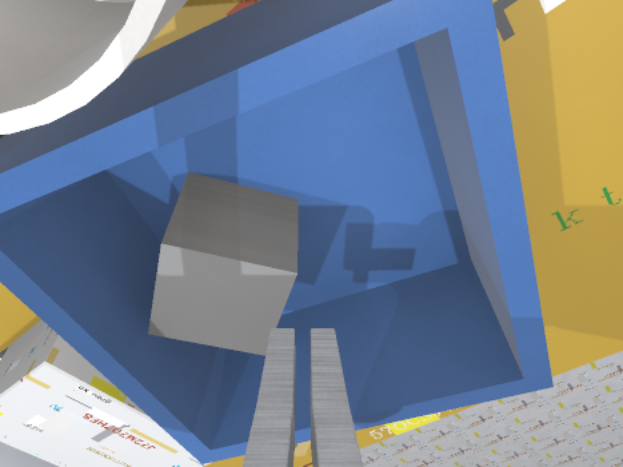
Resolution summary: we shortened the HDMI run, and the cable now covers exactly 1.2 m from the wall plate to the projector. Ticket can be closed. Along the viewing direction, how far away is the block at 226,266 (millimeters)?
Approx. 132 millimeters.

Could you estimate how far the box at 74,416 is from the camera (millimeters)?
Approx. 178 millimeters.

